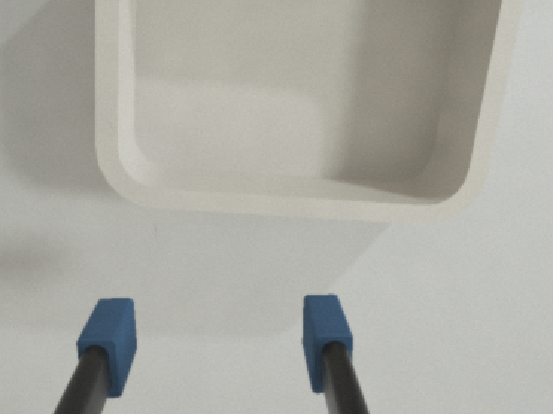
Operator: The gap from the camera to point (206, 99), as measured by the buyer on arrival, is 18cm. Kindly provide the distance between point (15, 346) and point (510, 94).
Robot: 22cm
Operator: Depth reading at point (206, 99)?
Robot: 18cm
